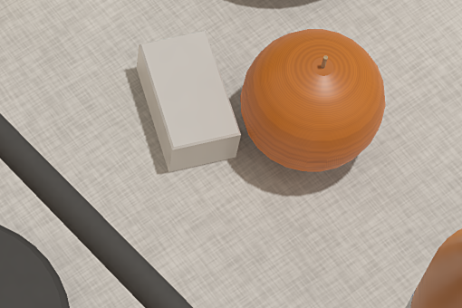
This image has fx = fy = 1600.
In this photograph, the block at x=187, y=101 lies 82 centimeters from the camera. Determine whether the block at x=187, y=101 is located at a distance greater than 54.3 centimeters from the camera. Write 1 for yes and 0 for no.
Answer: 1
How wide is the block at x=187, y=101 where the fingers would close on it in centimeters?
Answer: 4 centimeters.
